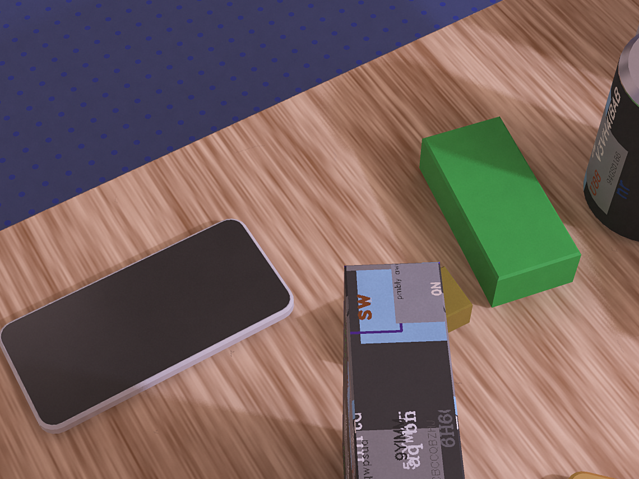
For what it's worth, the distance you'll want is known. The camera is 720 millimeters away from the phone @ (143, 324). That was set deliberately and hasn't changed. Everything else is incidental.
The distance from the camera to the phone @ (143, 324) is 720 millimeters.
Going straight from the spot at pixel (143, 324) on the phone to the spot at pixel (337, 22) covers 1243 millimeters.
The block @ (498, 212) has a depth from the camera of 735 millimeters.
